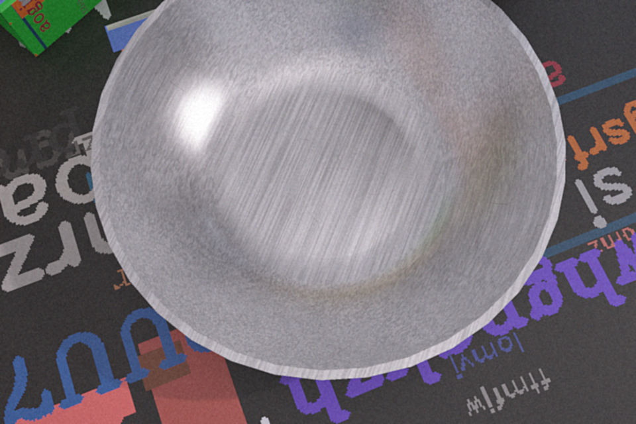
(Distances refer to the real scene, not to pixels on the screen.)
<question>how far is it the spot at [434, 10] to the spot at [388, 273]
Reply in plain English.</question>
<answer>I'd say 10.9 centimeters.</answer>
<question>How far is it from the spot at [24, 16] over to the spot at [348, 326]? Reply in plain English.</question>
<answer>I'd say 18.5 centimeters.</answer>
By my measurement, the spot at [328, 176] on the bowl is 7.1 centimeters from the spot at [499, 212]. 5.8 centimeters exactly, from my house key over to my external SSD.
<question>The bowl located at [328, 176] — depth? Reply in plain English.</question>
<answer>The camera is 26.8 centimeters from the bowl located at [328, 176].</answer>
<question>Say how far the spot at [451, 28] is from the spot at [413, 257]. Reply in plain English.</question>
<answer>It comes to 9.5 centimeters.</answer>
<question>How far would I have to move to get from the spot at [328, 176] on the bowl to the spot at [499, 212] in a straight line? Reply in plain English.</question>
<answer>It's 7.1 centimeters.</answer>
